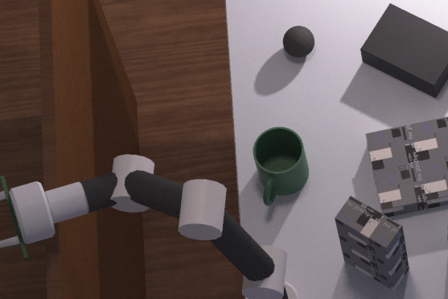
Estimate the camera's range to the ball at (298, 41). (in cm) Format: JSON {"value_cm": 380}
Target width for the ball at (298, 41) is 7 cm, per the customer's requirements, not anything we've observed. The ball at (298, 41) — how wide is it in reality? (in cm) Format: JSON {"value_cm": 5}
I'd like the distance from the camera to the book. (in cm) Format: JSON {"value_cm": 371}
